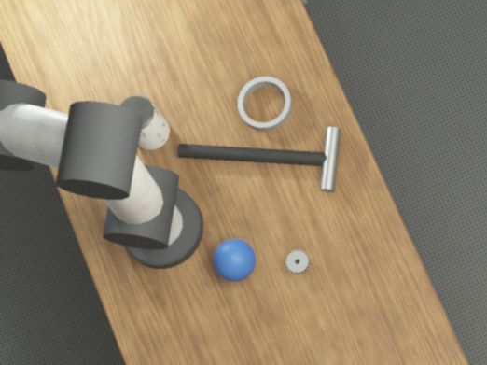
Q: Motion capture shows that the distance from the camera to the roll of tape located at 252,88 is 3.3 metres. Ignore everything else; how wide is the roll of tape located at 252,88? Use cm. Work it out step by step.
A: Depth ≈ 330.0 cm (given)
Edges: (241, 117), (288, 91)
Size in the image = √((288 − 241)² + (117 − 91)²) = 54 px
Focal length ≈ 1750 px
Real size = depth × size in the image / focal length = 330.0 × 54 / 1750 = 10.2 cm
